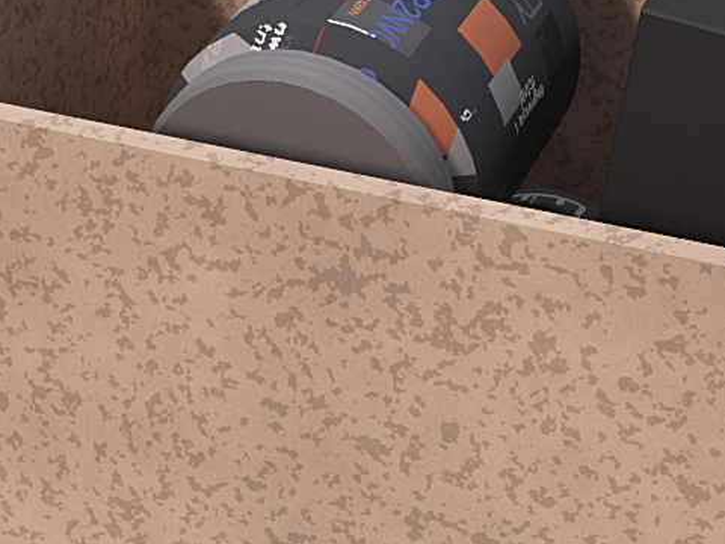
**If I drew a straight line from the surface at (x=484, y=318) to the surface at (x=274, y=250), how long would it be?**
0.049 m

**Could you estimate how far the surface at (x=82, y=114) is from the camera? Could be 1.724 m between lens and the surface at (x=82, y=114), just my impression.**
0.696 m

